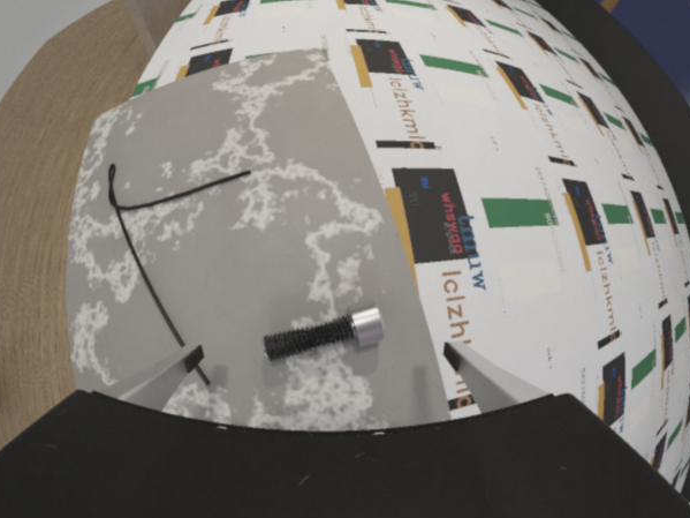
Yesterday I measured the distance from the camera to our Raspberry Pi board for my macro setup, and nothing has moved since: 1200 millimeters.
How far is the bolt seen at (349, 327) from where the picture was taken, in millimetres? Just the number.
145
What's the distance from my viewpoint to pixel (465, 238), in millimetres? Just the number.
186
